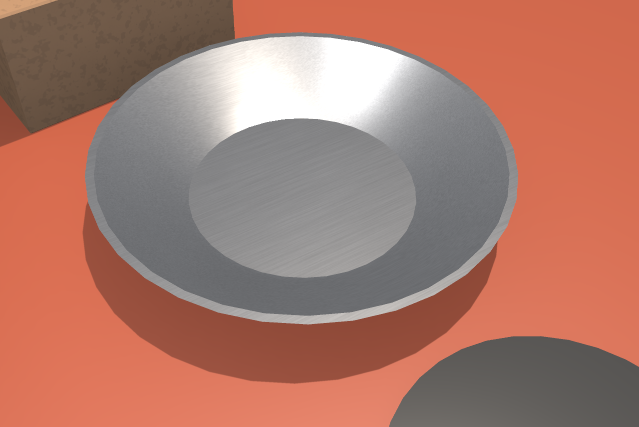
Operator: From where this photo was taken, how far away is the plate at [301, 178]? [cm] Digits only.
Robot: 28.7
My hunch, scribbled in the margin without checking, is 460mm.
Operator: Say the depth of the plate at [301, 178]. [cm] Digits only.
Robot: 28.7
